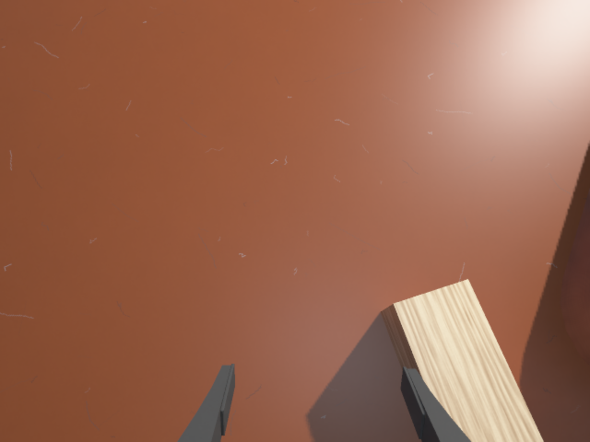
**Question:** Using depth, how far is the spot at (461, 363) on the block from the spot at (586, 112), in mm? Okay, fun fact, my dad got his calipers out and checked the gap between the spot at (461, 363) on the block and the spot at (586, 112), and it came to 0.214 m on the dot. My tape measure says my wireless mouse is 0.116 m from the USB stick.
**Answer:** 214 mm

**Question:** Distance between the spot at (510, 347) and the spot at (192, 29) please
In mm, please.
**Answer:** approximately 331 mm

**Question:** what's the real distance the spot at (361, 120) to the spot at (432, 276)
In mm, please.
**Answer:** approximately 123 mm

